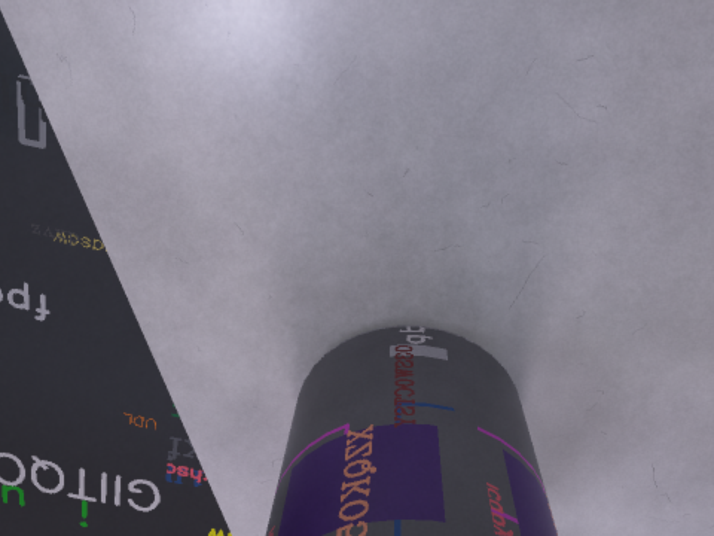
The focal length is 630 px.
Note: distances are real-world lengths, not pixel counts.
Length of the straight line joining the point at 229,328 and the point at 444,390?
Looks like 7.4 centimetres.
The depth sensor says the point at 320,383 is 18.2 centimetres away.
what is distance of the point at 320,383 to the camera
The depth is 18.2 centimetres.
